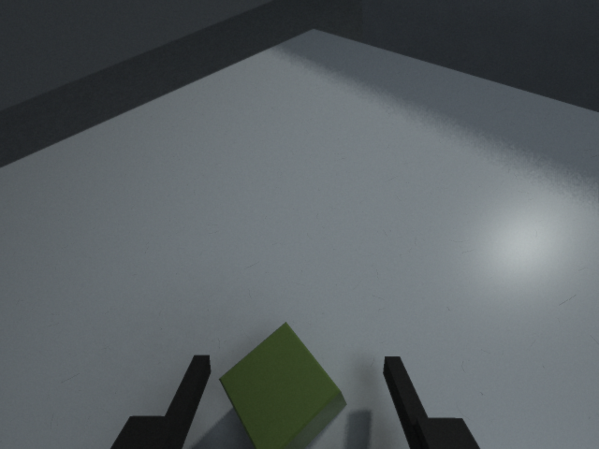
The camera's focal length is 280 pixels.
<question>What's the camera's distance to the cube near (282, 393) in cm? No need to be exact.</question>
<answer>Depth: 14 centimetres.</answer>
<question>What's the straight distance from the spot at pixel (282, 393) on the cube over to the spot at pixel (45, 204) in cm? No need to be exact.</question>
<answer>About 41 centimetres apart.</answer>
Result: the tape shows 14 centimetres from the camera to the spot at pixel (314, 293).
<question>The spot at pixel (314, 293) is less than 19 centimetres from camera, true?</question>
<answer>yep</answer>
